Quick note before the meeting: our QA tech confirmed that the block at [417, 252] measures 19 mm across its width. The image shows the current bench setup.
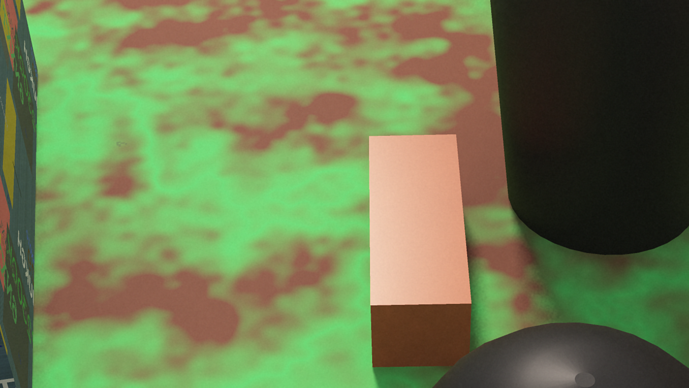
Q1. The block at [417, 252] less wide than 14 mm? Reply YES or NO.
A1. NO.

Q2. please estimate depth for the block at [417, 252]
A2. 267 mm.

